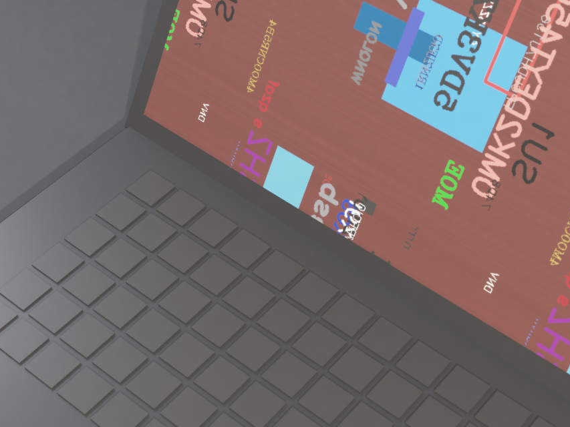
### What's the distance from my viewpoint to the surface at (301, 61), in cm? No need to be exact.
about 53 centimeters

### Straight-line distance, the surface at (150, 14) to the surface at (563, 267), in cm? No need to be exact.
about 29 centimeters

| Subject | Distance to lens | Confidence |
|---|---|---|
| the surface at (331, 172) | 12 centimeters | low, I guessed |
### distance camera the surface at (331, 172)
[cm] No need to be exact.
about 52 centimeters

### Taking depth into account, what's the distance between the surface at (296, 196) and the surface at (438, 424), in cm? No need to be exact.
about 12 centimeters

